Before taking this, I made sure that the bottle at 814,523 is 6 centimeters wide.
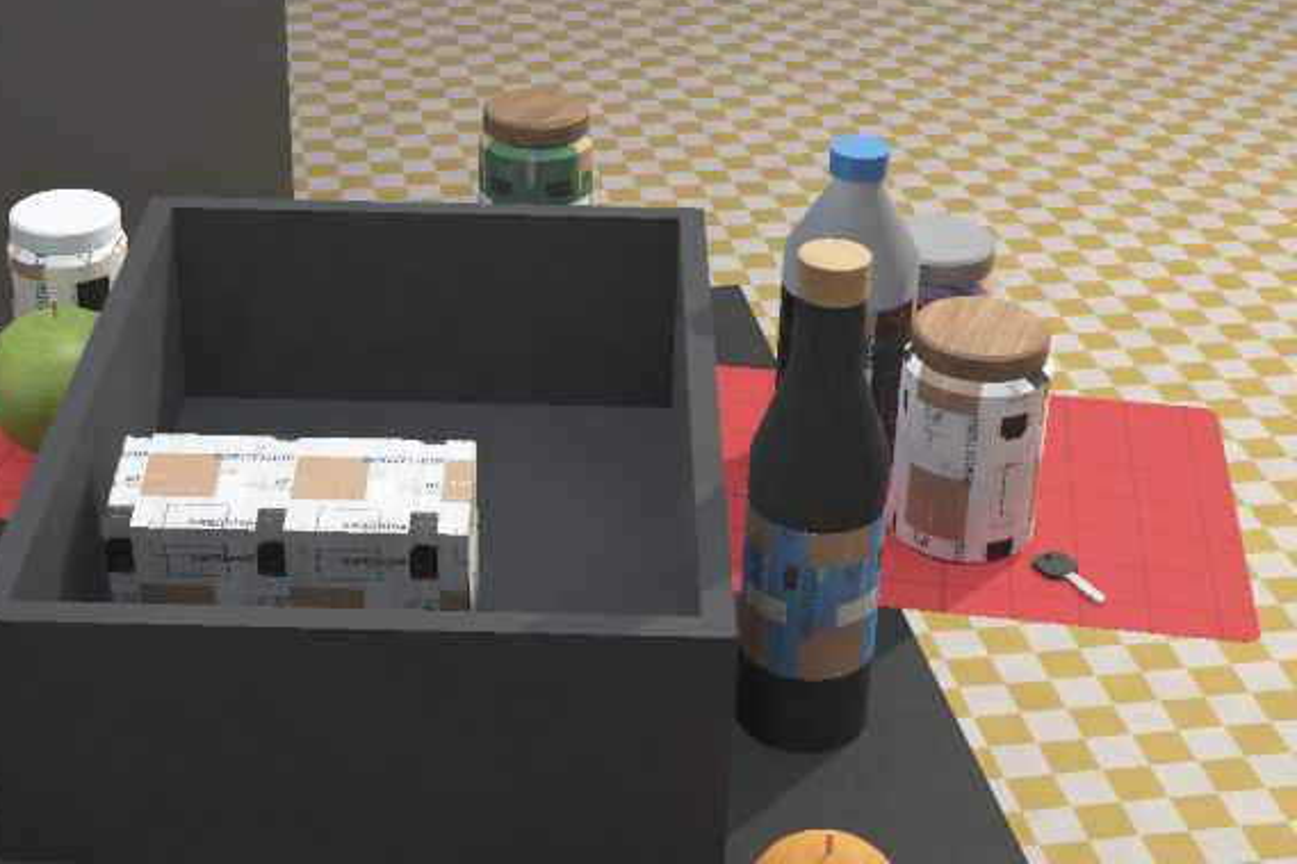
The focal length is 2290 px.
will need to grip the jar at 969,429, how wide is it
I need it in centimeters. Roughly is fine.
7 centimeters
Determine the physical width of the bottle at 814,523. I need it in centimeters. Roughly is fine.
6 centimeters
